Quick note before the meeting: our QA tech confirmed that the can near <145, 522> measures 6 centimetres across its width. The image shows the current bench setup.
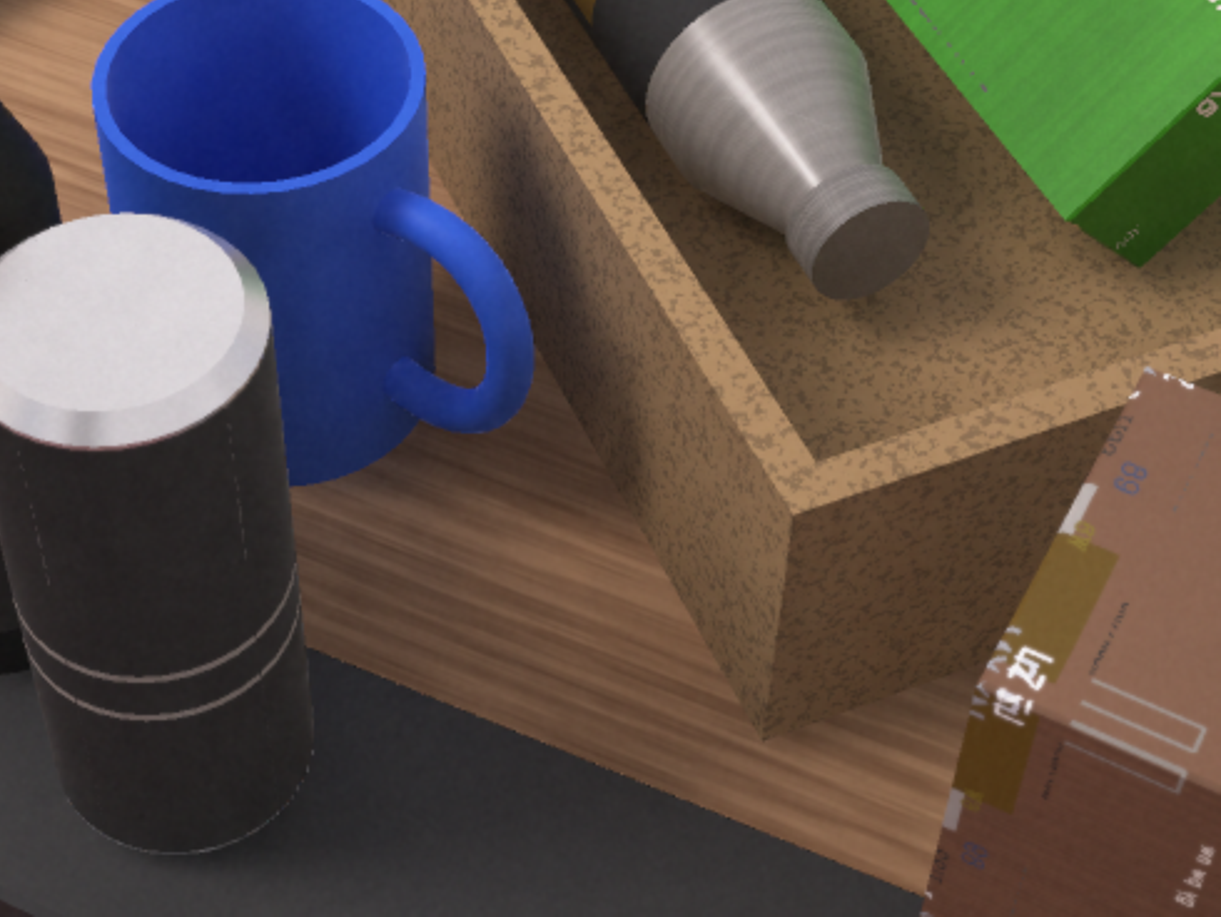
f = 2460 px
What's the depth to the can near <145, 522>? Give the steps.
Real span = 6.0 cm (your figure)
Edge pixels: (8, 568), (289, 499)
Apparent span = √((289 − 8)² + (568 − 499)²) = 289 px
Depth = focal length × real span / apparent span = 2460 × 6.0 / 289 = 51.1 cm
